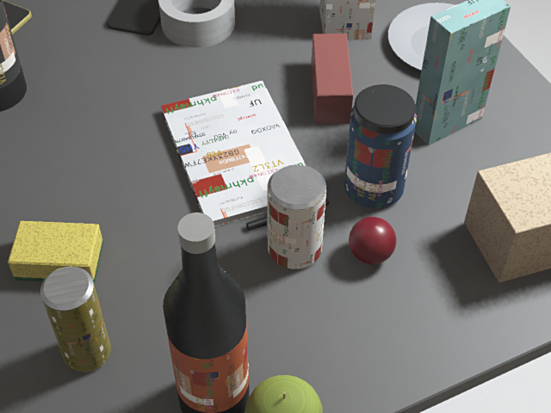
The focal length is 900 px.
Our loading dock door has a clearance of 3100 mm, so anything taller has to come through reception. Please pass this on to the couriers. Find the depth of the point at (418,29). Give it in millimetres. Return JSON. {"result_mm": 1351}
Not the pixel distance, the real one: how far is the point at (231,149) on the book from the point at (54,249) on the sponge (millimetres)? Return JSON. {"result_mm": 270}
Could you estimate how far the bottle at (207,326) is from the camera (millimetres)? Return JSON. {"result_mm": 798}
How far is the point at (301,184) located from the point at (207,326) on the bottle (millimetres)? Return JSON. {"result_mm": 259}
